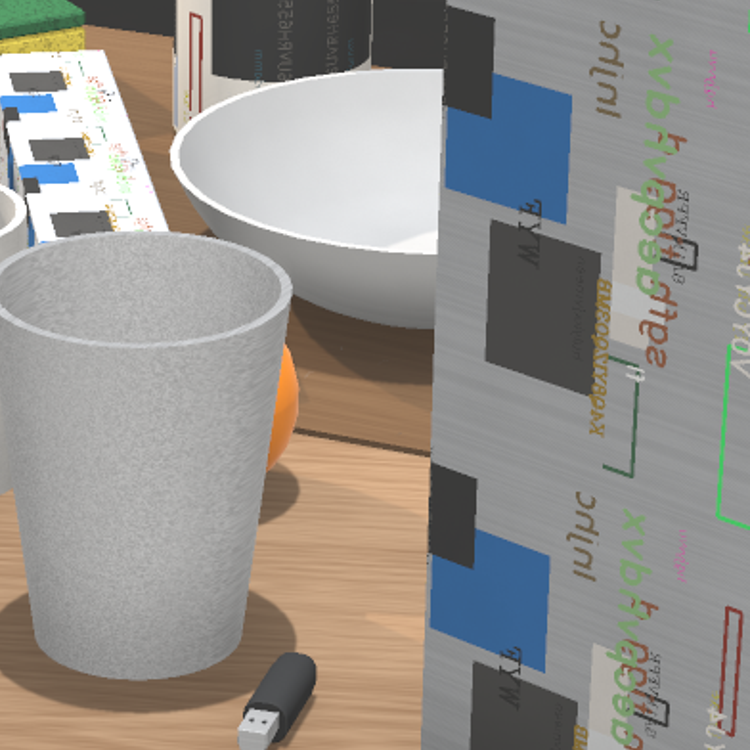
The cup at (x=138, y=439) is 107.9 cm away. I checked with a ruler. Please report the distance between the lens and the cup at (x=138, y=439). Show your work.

Distance ≈ 107.9 cm (your figure)
So the depth is 107.9 cm.
